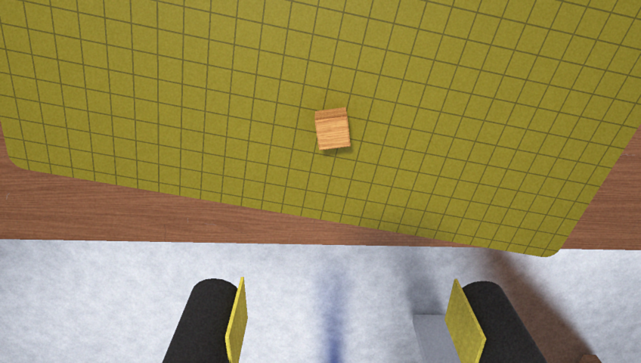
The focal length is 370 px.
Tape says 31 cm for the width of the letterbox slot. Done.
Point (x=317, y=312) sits 179 cm from the camera.
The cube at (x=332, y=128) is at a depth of 36 cm.
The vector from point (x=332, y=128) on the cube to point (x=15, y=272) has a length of 197 cm.
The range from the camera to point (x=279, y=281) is 170 cm.
